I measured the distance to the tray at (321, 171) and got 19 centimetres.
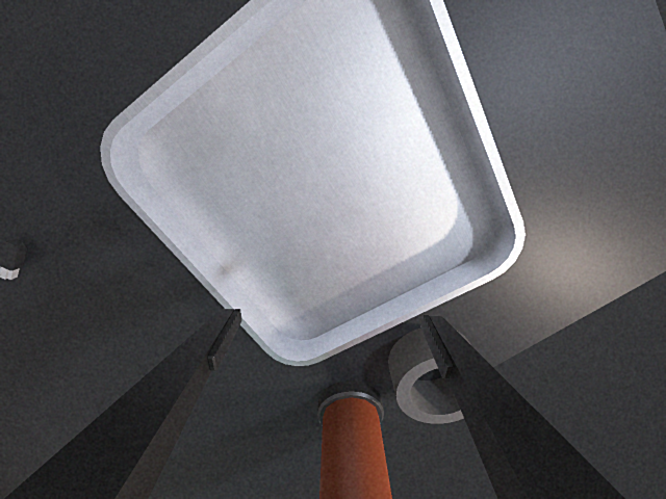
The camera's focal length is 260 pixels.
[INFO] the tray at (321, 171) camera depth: 19 centimetres
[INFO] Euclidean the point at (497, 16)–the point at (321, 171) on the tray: 14 centimetres
